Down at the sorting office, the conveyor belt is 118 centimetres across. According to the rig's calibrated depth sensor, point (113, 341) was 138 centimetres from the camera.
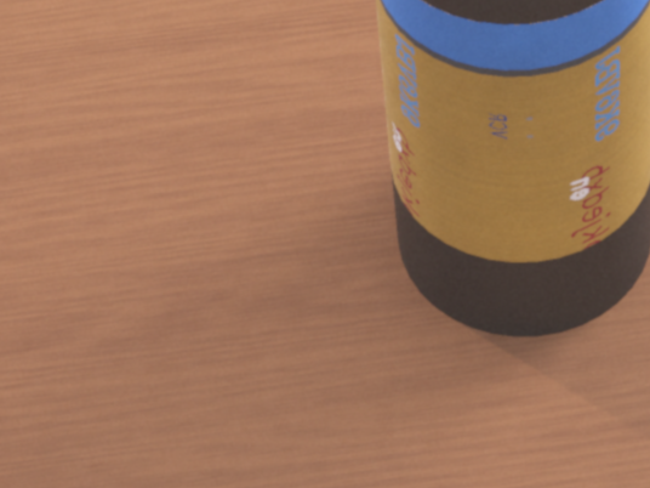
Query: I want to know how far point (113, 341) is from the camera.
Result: 138 centimetres
